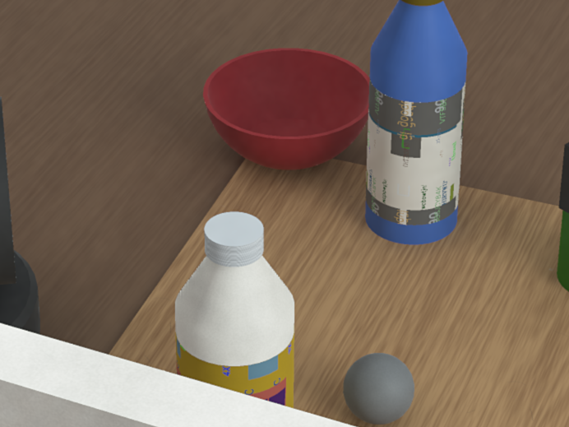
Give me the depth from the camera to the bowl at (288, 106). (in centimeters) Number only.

148.3

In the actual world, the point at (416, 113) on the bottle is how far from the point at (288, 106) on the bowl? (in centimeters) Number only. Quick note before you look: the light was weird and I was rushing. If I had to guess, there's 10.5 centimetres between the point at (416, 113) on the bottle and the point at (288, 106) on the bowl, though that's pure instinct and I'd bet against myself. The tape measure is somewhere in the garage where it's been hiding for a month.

18.5

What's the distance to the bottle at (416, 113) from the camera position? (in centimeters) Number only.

131.6

